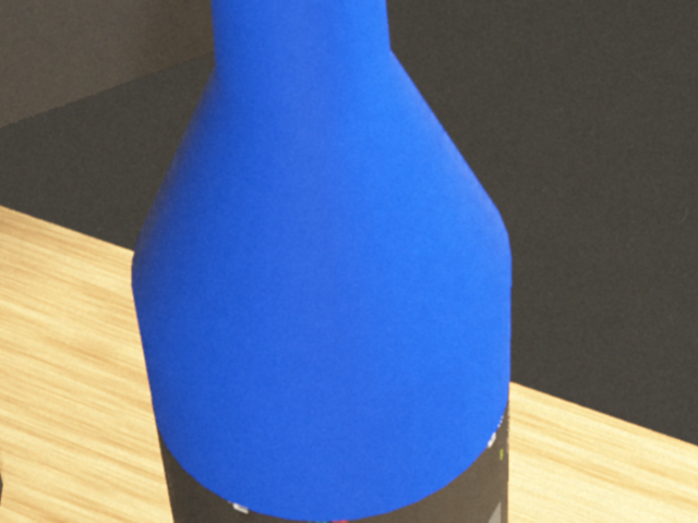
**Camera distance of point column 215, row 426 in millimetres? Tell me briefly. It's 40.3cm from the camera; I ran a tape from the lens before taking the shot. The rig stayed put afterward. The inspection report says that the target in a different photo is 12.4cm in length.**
The camera sees point column 215, row 426 at a depth of 403mm.

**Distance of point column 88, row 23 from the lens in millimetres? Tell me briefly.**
The camera is separated from point column 88, row 23 by 599mm.

